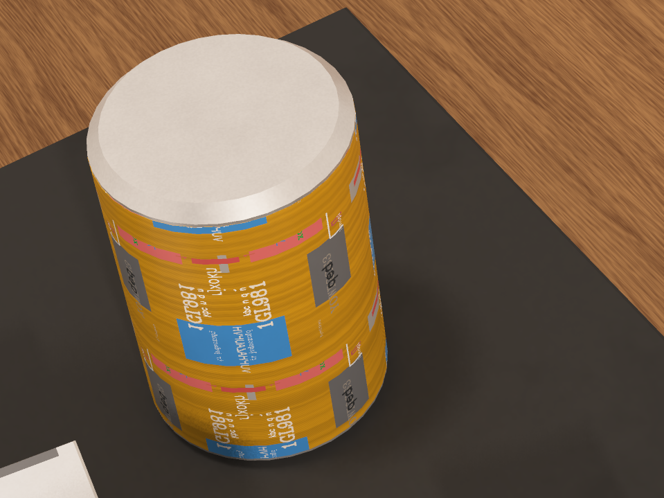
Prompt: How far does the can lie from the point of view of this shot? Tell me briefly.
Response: The can sits 53.5 centimetres from the camera.

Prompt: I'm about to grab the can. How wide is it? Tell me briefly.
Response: The true width of the can is 7.2 centimetres.

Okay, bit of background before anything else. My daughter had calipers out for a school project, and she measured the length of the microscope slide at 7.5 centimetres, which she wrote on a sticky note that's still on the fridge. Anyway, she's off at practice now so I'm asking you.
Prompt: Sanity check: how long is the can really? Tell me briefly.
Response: The overall length of the can works out to 12.6 centimetres.

